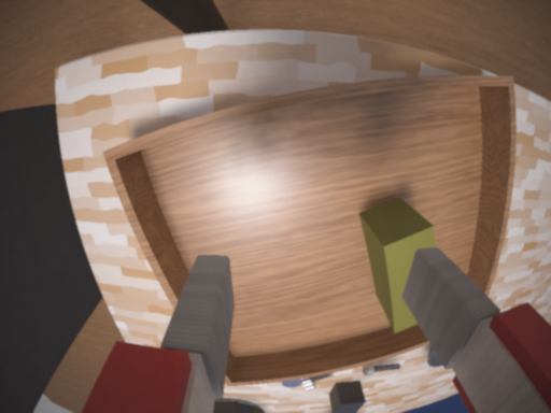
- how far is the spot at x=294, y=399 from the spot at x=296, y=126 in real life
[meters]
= 0.323
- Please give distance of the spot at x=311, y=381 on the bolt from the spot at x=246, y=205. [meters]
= 0.195
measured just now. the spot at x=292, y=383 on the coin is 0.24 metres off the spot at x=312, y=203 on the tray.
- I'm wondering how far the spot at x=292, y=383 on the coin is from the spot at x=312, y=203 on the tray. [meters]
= 0.24
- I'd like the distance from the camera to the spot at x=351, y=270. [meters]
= 0.2
